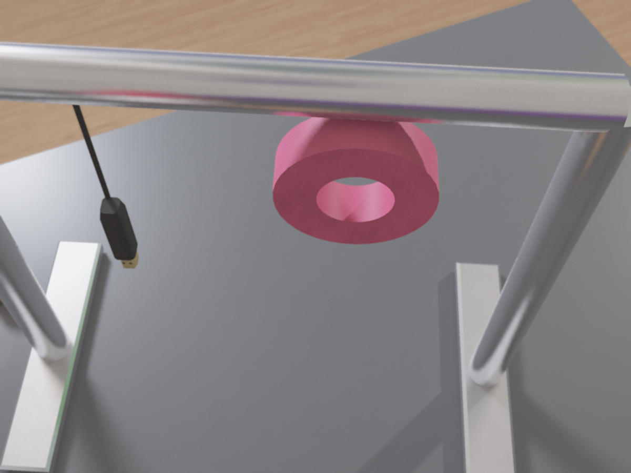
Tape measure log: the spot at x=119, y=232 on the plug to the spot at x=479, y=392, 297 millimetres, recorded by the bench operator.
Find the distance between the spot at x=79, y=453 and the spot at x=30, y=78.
325 millimetres

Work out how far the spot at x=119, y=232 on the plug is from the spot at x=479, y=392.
297 millimetres

